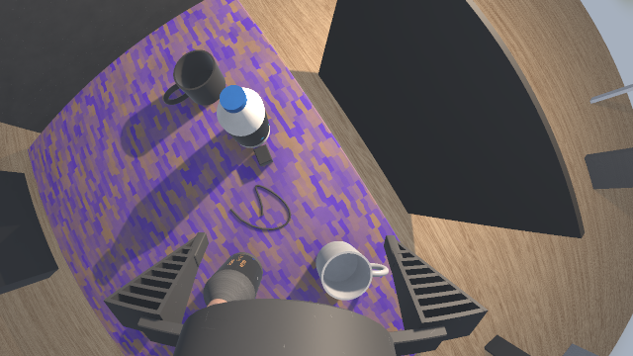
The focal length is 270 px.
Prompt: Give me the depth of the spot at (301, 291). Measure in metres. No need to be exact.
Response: 0.44

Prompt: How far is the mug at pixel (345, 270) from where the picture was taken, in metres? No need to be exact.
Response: 0.44

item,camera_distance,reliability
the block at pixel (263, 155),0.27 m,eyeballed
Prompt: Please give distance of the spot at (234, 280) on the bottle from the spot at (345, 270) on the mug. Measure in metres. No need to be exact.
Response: 0.21

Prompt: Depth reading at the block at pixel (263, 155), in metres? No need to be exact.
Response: 0.42

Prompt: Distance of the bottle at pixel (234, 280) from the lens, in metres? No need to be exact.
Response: 0.3

